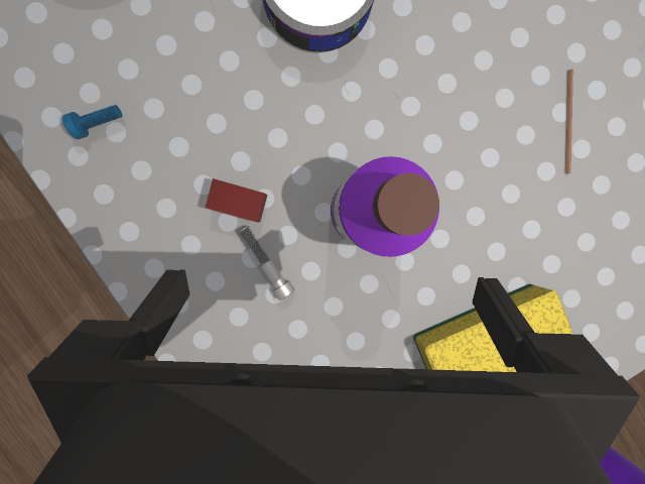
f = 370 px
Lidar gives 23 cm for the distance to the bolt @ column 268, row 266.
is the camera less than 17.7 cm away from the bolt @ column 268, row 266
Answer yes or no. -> no
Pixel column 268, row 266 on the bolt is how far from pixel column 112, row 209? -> Straight line: 10.6 cm.
